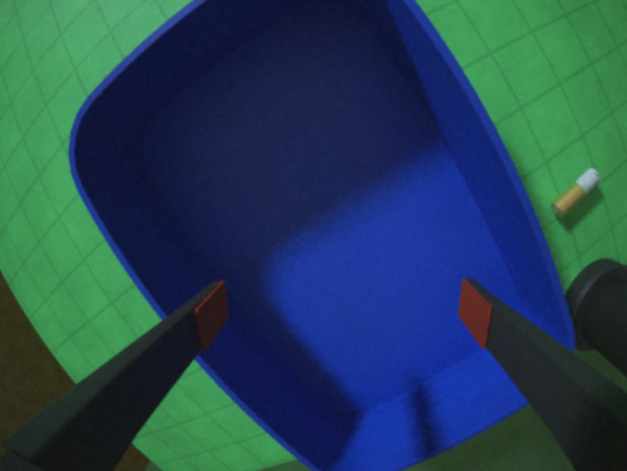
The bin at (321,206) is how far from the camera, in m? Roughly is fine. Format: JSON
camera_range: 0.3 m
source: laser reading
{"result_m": 0.3}
